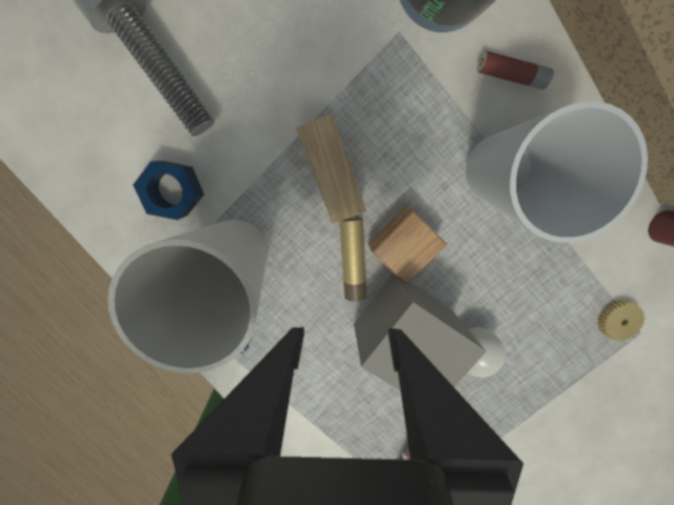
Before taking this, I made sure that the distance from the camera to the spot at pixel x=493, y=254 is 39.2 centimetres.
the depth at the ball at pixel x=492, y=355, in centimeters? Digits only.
36.8
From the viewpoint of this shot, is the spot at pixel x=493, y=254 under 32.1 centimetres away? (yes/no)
No.
